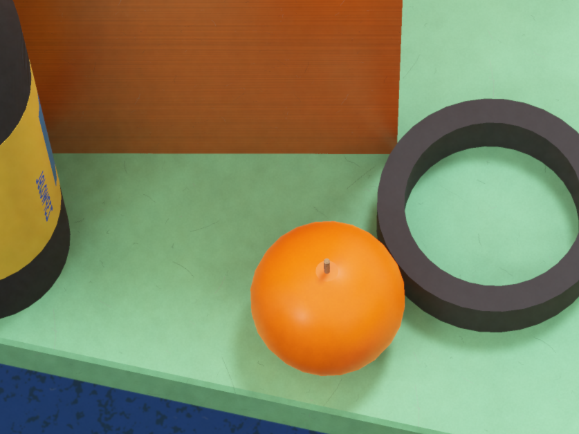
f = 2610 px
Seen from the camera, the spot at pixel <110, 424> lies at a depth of 2050 mm.
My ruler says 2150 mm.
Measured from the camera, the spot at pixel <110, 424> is 2150 mm away.
